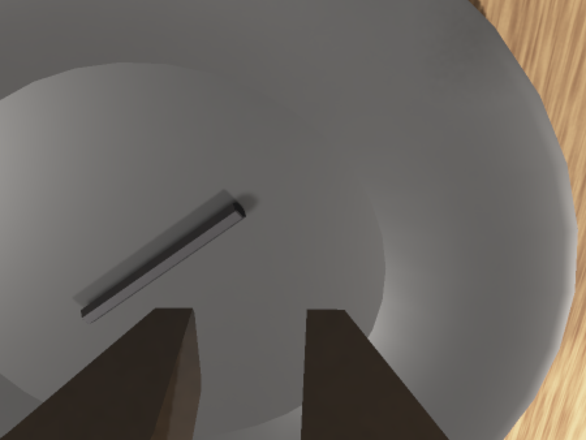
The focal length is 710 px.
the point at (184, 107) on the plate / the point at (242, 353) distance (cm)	6.9
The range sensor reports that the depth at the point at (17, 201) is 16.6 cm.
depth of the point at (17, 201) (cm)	16.6
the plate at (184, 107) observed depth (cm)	15.3
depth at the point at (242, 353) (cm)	18.9
